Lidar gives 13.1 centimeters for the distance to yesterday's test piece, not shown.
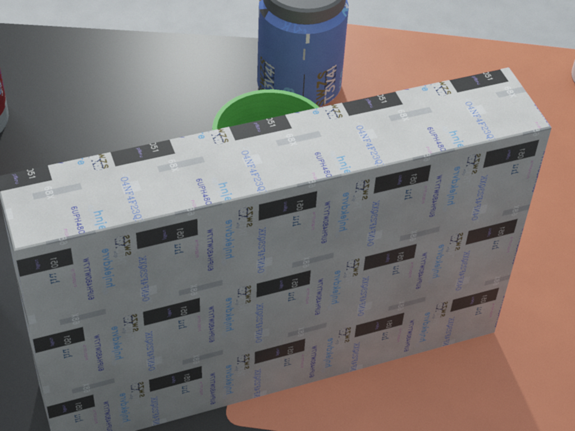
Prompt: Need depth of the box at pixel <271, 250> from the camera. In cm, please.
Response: Around 66.1 centimeters.

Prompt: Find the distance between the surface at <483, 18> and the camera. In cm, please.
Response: The camera is 200.7 centimeters from the surface at <483, 18>.

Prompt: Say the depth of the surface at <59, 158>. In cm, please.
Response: Depth: 90.6 centimeters.

